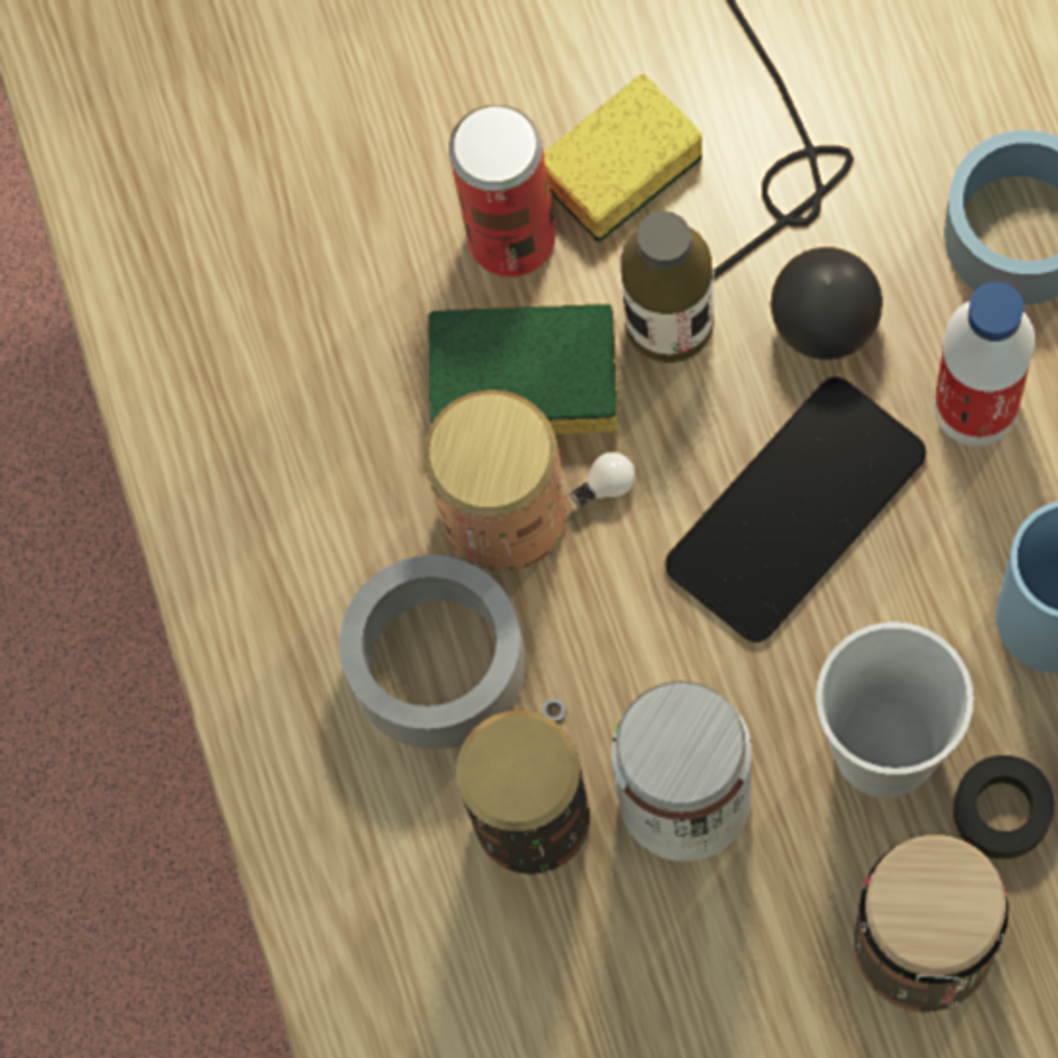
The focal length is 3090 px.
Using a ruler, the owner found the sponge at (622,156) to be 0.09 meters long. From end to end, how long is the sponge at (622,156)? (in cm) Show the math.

Physical size ≈ 9.0 cm, as given
So the length is 9.0 cm.
